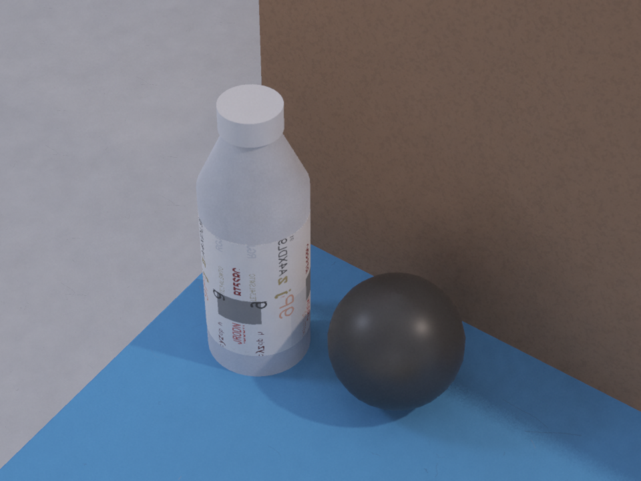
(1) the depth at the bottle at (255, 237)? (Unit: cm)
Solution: 59.4 cm
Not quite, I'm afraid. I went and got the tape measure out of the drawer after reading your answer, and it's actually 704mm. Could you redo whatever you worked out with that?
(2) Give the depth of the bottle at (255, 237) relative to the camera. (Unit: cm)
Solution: 70.4 cm
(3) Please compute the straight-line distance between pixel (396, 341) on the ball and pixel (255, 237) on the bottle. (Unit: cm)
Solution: 9.5 cm
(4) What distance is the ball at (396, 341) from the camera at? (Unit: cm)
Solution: 70.6 cm
